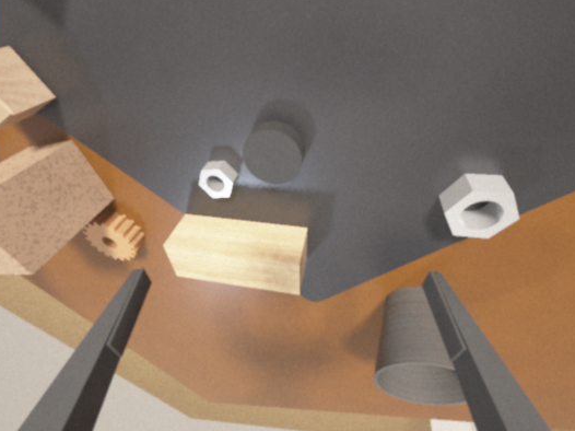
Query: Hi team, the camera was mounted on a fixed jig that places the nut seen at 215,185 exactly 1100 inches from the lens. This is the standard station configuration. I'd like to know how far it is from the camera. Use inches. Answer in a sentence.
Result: About 9.4 inches, going by the photo. Is 1100 inches a typo?
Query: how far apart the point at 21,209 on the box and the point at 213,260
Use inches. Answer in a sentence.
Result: The distance is about 5.6 inches.
